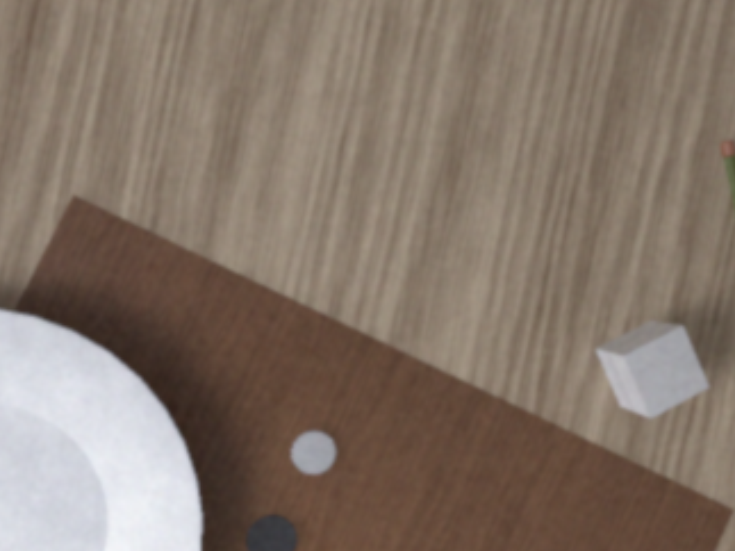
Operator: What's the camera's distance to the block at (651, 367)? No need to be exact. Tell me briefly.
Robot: Approximately 0.38 meters.
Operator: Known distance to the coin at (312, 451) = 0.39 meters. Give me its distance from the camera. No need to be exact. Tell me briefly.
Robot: That's given as 0.39 meters.
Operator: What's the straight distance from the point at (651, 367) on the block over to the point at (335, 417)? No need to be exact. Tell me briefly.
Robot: 0.16 meters
